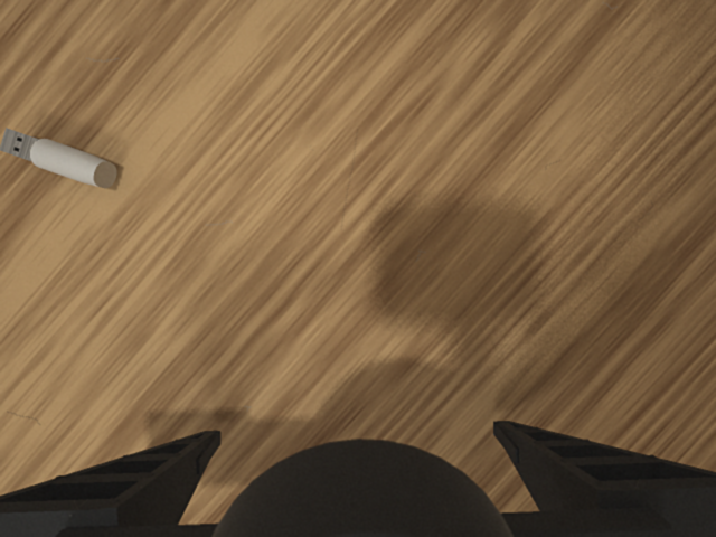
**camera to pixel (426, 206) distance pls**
The camera is 13.2 cm from pixel (426, 206).

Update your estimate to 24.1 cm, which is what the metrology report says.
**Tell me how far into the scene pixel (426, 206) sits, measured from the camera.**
No need to estimate: it's 24.1 cm.

